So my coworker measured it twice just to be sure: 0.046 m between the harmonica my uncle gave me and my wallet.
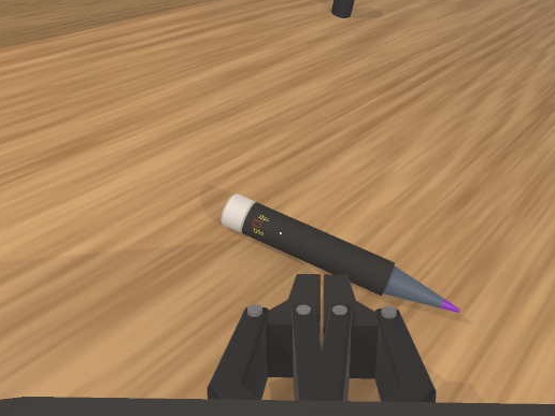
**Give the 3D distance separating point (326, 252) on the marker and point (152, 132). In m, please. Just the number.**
0.113

